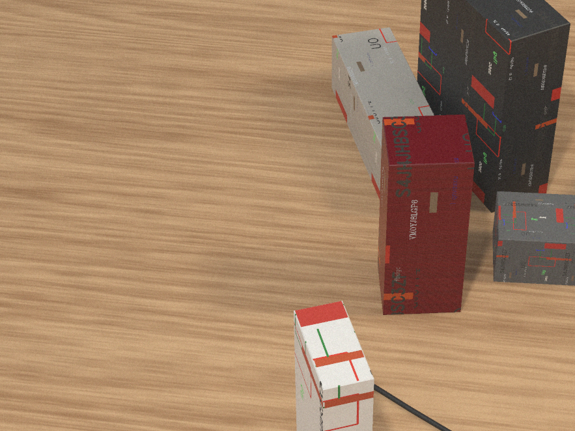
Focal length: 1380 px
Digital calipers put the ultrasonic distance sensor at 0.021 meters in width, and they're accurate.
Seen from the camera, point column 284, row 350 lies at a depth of 1.24 meters.
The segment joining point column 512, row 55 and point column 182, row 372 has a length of 0.41 meters.
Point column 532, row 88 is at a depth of 1.29 meters.
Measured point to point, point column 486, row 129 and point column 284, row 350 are 0.29 meters apart.
